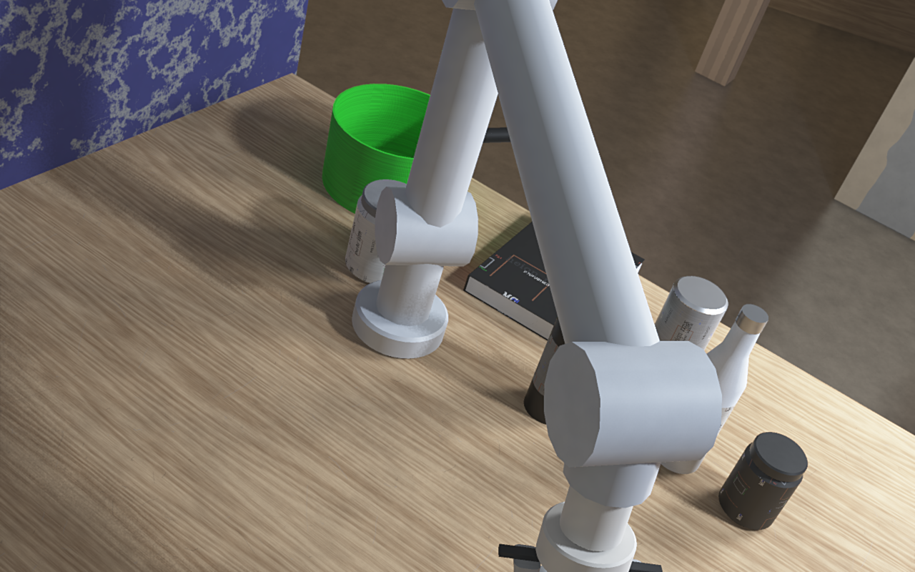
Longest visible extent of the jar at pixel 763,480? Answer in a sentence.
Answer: It's about 114 mm long.
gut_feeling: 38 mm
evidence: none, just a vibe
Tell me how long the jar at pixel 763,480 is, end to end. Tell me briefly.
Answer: 114 mm or so.
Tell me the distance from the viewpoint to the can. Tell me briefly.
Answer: Roughly 1307 mm.
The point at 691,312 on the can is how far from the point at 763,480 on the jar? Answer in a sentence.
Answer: They're about 255 mm apart.
